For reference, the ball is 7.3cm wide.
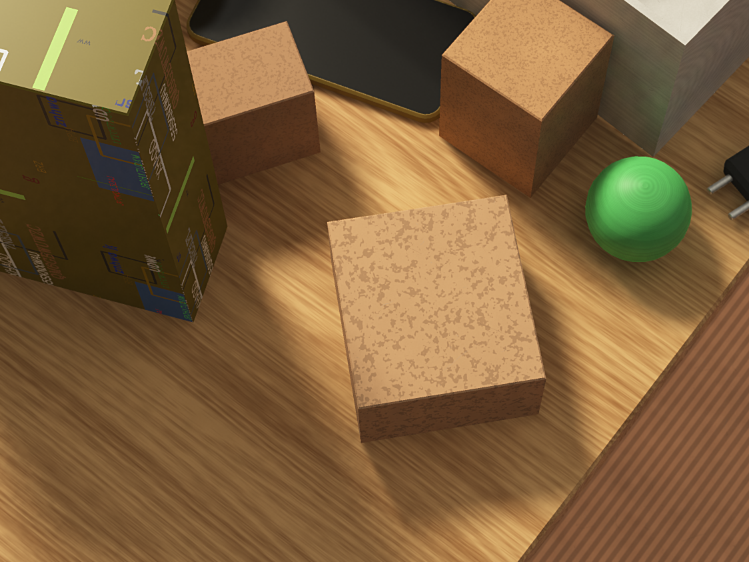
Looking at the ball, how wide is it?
7.3cm

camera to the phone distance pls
127.1cm

